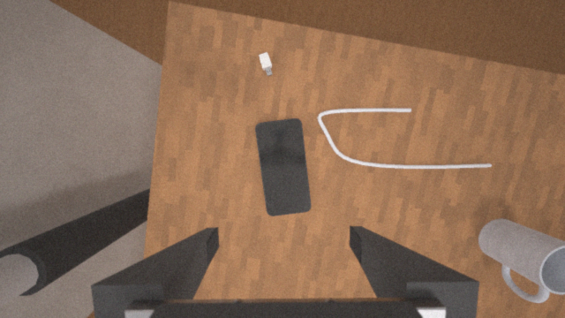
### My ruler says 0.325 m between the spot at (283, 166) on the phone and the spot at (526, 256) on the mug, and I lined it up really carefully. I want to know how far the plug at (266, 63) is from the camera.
about 0.282 m

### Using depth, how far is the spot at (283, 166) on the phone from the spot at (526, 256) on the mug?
0.325 m

